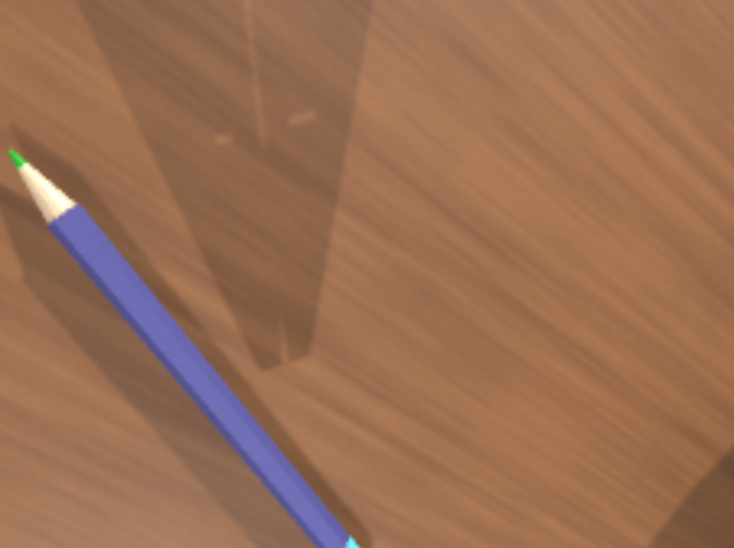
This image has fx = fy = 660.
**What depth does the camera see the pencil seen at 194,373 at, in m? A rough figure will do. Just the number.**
0.13

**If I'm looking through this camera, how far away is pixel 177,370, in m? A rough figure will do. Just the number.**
0.13

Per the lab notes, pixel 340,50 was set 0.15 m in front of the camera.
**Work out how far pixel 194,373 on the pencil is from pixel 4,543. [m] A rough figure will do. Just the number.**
0.06

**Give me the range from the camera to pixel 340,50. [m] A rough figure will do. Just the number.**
0.15

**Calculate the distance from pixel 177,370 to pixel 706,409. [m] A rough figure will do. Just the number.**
0.15

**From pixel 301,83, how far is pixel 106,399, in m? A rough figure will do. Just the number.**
0.08

